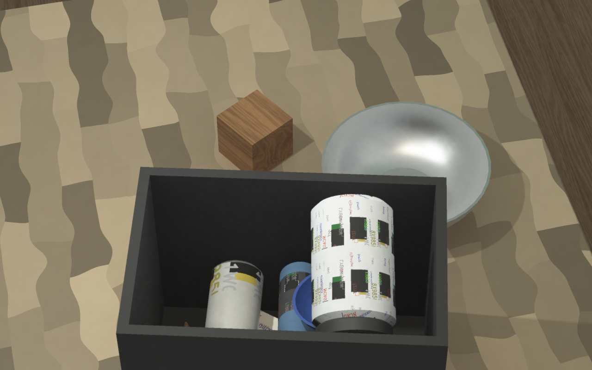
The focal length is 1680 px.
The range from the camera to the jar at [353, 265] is 1.55m.
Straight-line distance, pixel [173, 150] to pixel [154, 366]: 0.45m.
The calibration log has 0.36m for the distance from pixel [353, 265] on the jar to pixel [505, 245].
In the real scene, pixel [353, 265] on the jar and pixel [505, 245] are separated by 0.36m, point to point.
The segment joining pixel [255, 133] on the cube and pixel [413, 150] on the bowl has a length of 0.19m.
